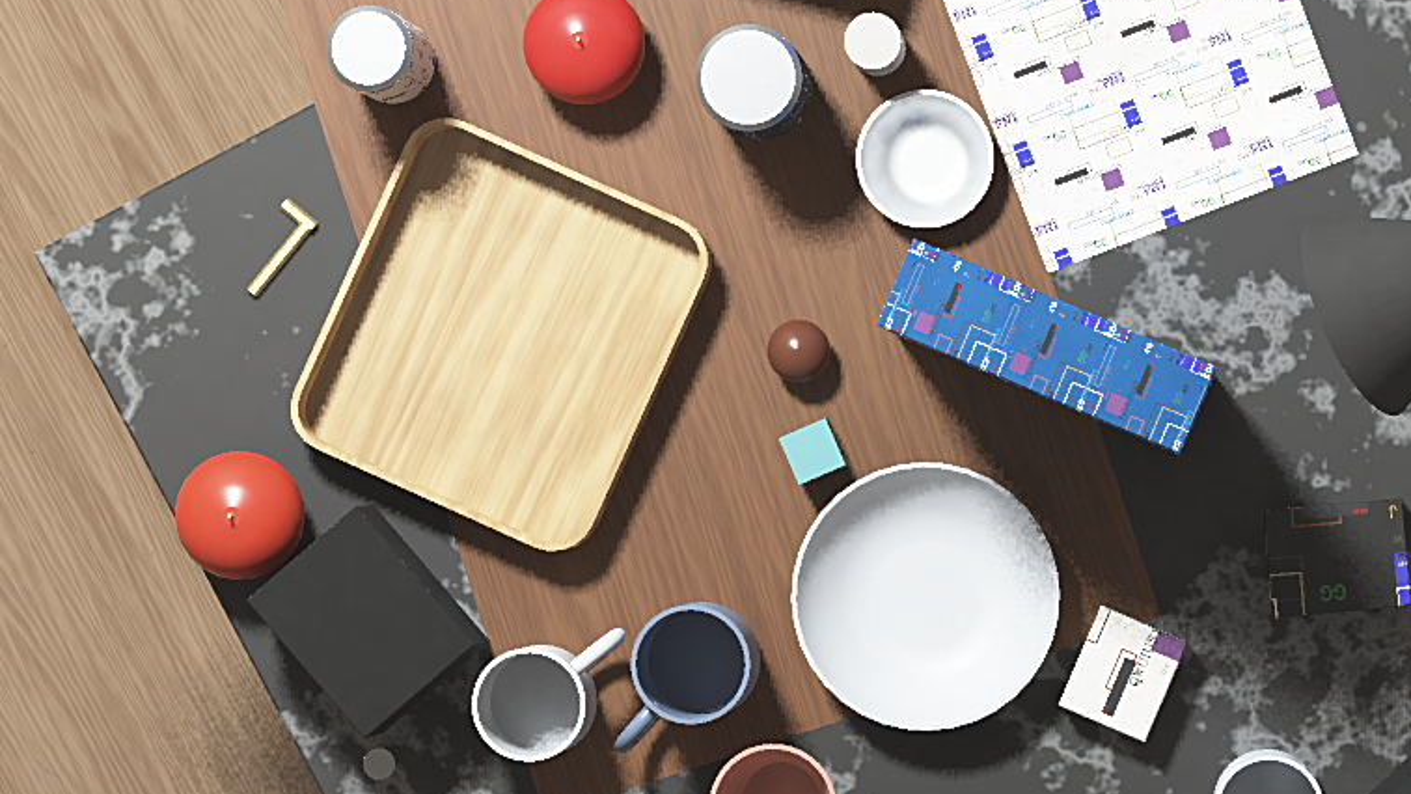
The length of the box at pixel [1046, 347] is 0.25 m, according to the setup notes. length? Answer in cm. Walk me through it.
Actual span = 25.0 cm (as stated)
Answer: 25.0 cm
